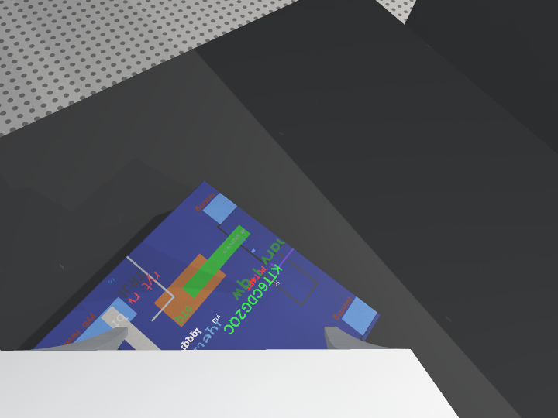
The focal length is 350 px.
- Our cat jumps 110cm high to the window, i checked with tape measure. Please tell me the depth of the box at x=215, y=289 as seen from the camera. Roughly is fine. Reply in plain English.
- Looks like 20cm.
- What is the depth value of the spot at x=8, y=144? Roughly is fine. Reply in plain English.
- Roughly 25cm from the viewpoint.
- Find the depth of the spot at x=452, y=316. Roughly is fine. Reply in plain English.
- Maybe 23cm.
